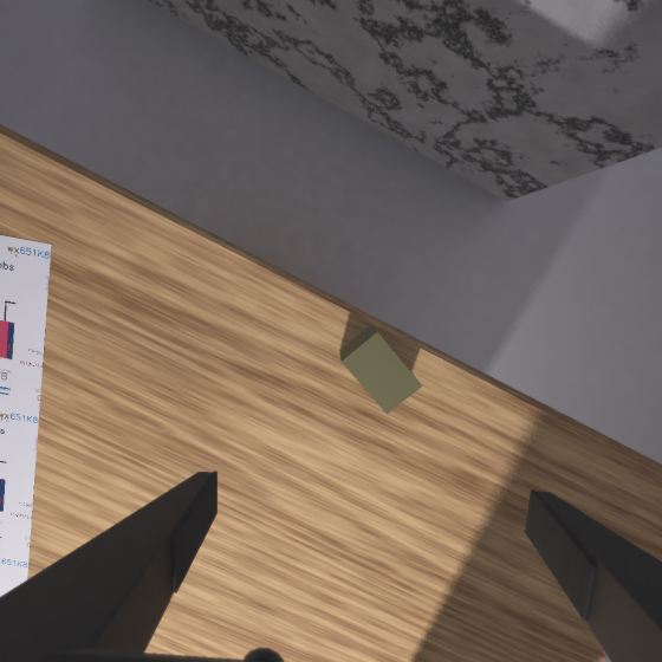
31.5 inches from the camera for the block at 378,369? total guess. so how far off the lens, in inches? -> Around 7.3 inches.
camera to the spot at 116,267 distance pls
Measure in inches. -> Around 7.9 inches.
